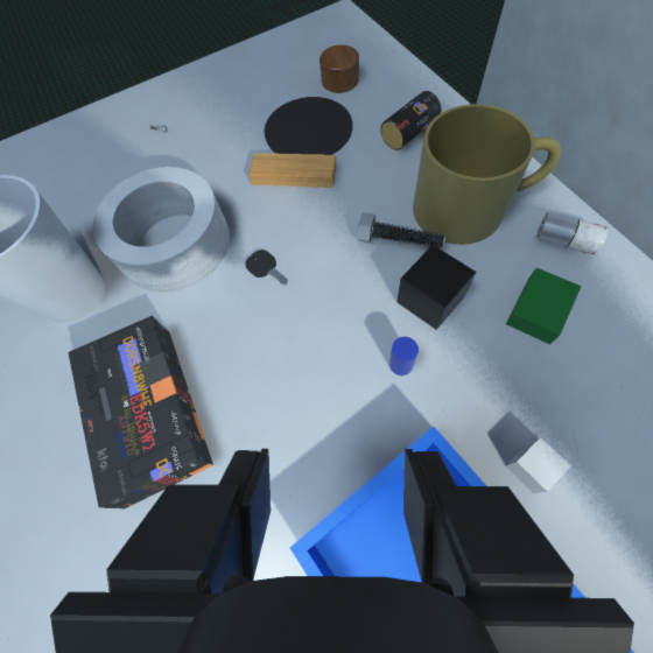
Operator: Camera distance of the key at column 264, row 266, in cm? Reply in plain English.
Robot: About 38.8 cm from the camera.
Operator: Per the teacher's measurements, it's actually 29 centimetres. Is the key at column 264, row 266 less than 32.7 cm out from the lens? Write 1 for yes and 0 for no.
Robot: 1
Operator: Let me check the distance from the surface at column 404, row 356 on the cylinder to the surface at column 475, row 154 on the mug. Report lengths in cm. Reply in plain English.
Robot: 16.7 cm
